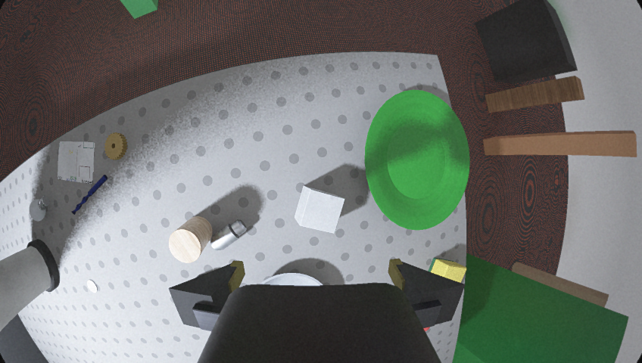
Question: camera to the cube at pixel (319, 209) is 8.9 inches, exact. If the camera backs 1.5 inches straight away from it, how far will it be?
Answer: That would be 10.4 inches.

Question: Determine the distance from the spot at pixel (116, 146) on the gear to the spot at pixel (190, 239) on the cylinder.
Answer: I get 6 inches.

